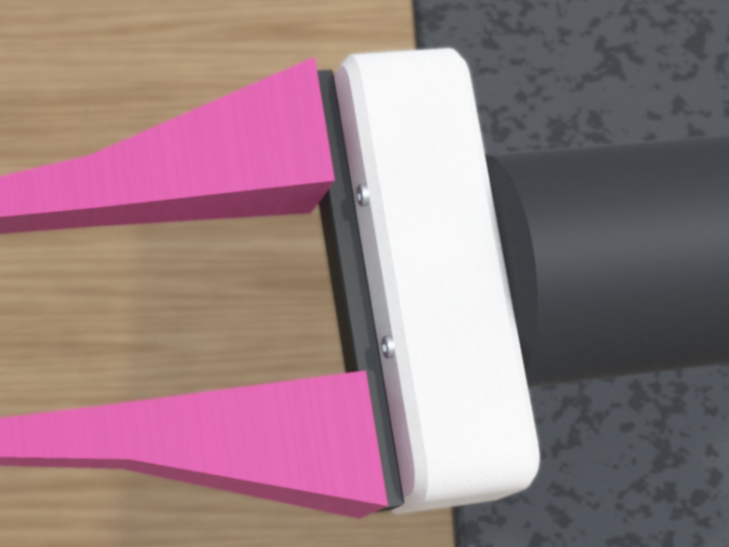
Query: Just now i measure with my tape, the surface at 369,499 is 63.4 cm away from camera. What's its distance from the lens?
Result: 63.4 cm
